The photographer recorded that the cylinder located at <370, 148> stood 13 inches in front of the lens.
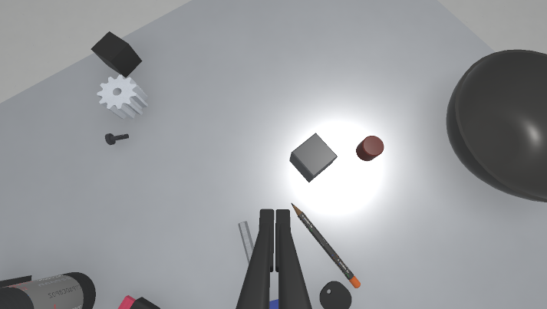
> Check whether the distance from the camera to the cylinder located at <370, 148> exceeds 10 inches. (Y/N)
Y.
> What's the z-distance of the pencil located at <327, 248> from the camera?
12 inches.
